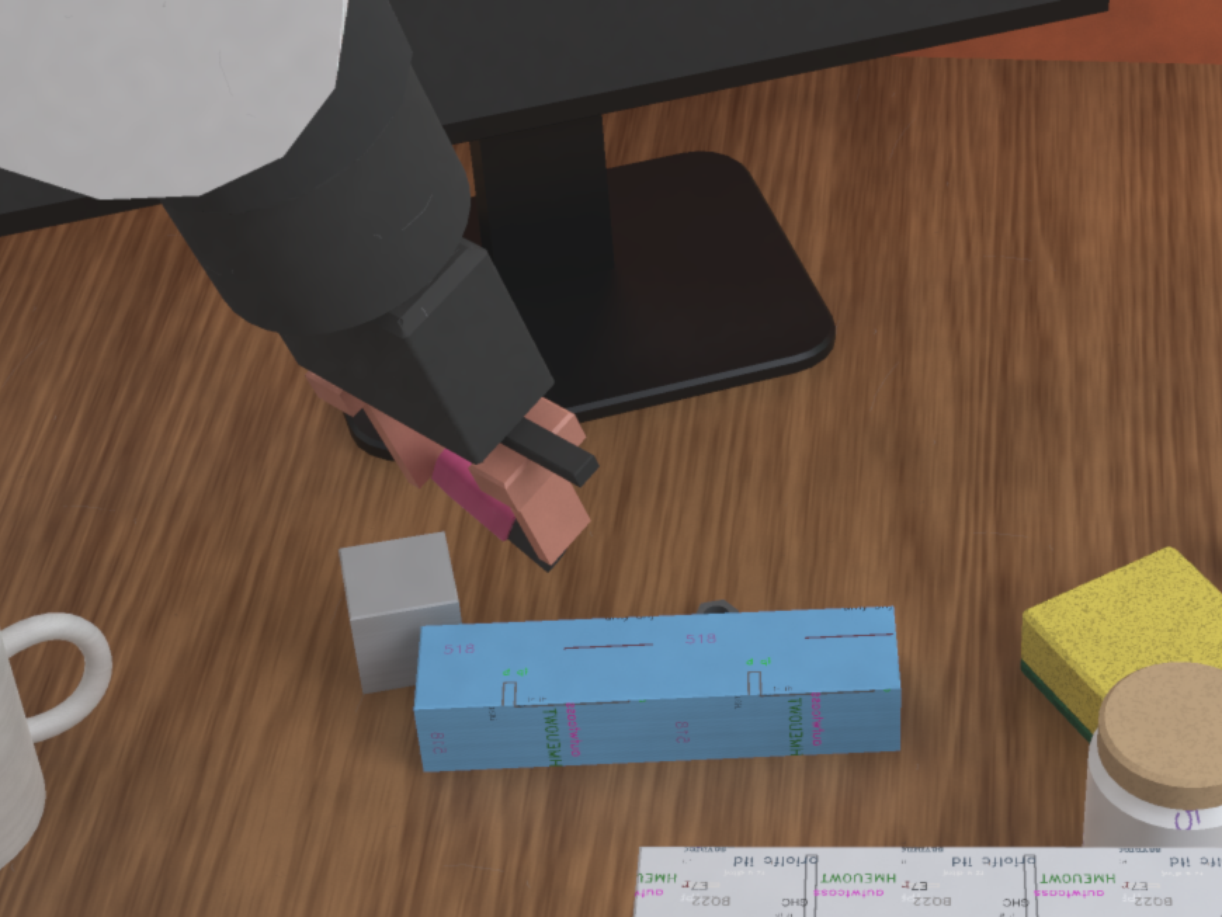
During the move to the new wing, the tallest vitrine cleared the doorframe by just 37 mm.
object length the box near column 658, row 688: 182 mm
